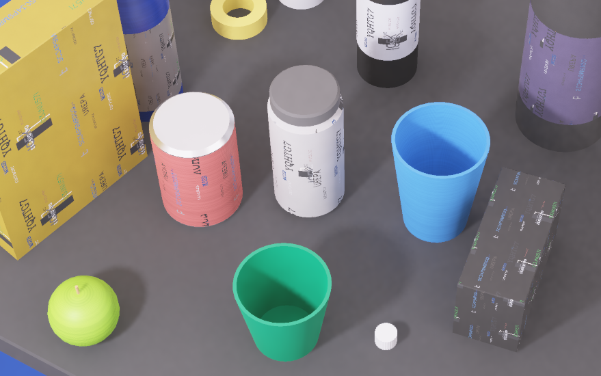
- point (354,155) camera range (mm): 1289
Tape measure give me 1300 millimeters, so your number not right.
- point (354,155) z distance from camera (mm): 1300
